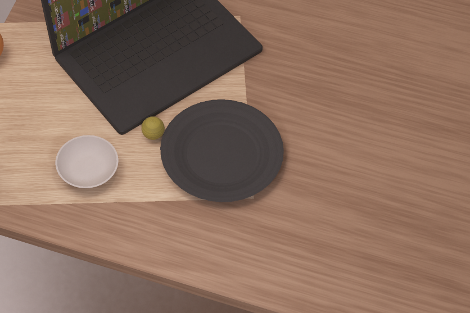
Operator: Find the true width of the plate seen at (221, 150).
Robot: Maybe 0.21 m.
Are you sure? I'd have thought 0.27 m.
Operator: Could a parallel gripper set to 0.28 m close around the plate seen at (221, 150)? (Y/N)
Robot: Y
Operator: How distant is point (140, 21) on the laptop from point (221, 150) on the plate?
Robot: About 0.31 m apart.
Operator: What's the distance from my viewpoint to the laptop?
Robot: I'd estimate 2.29 m.
